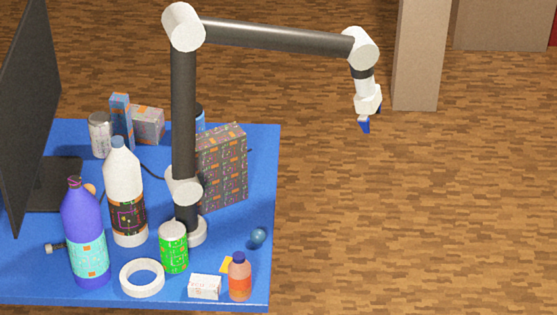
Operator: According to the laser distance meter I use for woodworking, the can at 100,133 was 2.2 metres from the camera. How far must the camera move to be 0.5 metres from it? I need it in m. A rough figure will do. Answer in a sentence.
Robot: That comes to 1.7 metres.
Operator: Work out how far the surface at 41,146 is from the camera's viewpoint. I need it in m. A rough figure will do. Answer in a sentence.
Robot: The surface at 41,146 has a depth from the camera of 2.1 metres.
